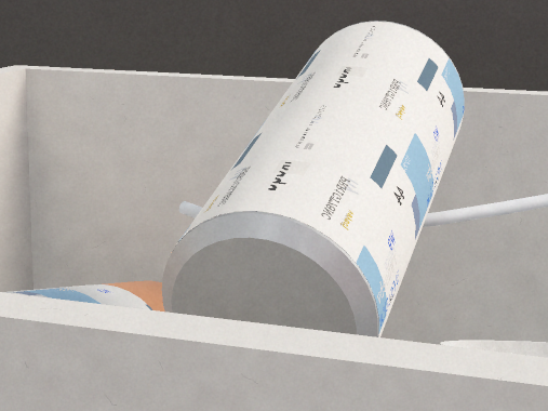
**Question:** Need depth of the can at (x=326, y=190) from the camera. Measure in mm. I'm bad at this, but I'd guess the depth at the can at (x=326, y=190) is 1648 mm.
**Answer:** 276 mm

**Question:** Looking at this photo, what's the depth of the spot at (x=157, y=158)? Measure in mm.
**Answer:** 480 mm

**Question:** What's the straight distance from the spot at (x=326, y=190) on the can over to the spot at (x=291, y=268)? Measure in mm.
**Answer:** 23 mm

